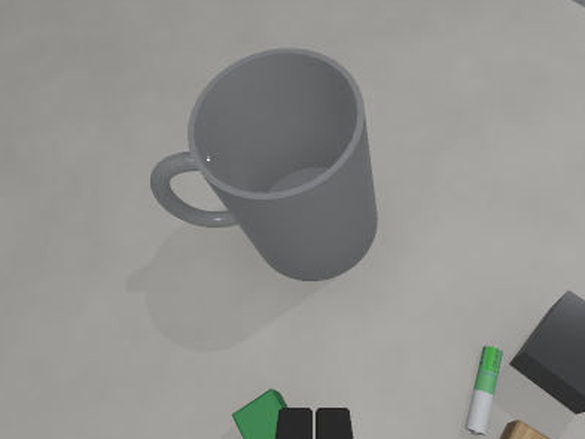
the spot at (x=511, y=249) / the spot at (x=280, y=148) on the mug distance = 151 mm
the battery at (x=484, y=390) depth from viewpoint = 262 mm
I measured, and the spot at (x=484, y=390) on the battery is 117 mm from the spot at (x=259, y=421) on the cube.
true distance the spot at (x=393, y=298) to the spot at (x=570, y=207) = 120 mm
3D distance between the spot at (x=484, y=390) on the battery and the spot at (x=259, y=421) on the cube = 117 mm
